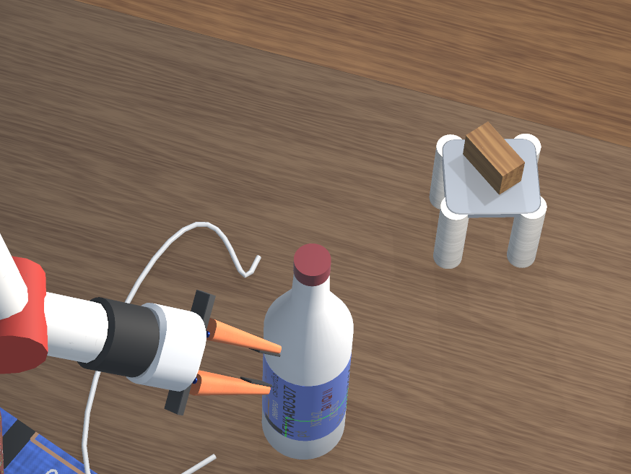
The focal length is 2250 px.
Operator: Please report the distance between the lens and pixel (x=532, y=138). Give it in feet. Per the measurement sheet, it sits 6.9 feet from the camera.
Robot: 6.9 feet
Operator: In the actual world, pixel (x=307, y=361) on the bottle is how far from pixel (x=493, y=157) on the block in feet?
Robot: ~1 foot
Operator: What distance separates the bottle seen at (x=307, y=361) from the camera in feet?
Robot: ~6.1 feet
